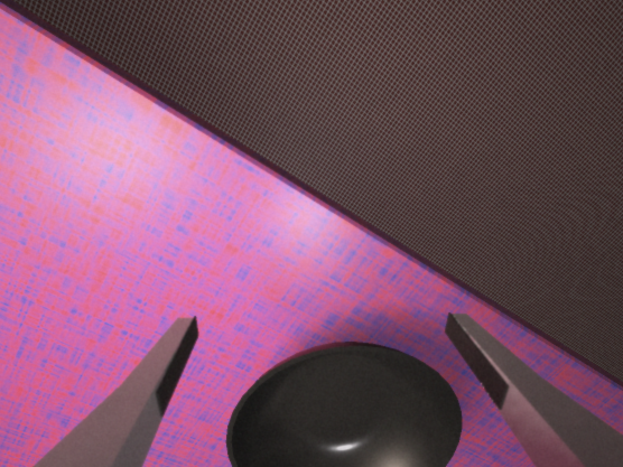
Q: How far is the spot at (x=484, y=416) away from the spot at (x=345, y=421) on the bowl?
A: 9.9 centimetres
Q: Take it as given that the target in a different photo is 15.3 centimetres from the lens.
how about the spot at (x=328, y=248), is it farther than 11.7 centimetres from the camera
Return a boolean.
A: True
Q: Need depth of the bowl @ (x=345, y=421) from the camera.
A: 19.6 centimetres
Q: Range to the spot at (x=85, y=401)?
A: 17.9 centimetres
